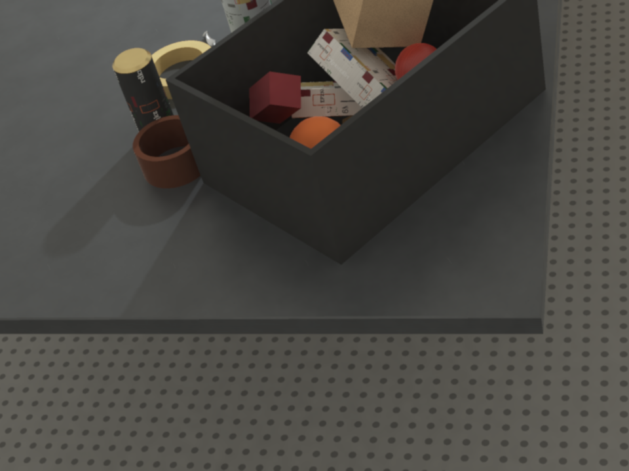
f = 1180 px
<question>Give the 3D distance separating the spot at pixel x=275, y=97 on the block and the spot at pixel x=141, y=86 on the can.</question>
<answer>0.21 m</answer>
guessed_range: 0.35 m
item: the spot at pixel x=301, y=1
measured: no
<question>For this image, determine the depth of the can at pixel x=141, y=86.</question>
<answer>1.54 m</answer>
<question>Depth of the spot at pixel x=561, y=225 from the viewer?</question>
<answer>2.29 m</answer>
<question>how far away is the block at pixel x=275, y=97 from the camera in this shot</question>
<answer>1.44 m</answer>
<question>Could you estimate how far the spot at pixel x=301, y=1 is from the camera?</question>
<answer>1.52 m</answer>
